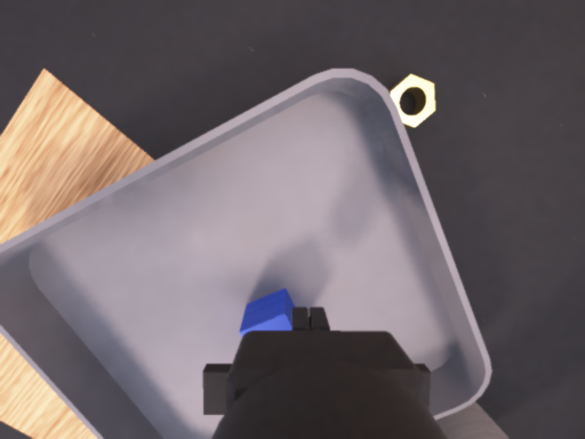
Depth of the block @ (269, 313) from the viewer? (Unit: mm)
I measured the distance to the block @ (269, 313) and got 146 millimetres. 146 millimetres
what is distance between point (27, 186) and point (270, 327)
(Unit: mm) 155 millimetres
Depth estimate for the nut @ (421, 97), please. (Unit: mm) 137 millimetres
